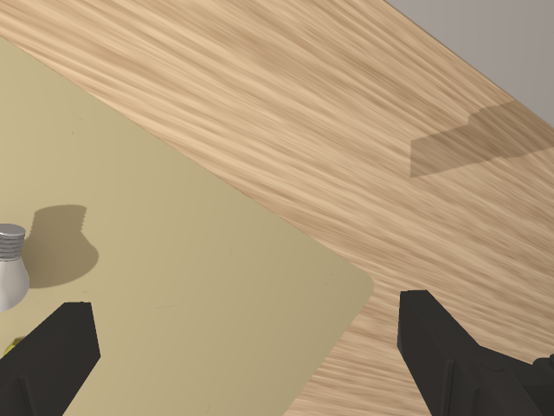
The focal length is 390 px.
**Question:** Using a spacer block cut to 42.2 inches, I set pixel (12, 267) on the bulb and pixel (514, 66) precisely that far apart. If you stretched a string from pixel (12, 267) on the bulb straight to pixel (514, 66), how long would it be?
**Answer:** 42.2 inches

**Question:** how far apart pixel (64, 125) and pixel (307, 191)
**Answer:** Approximately 4.6 inches

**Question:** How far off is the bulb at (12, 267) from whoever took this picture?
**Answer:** Approximately 6.2 inches

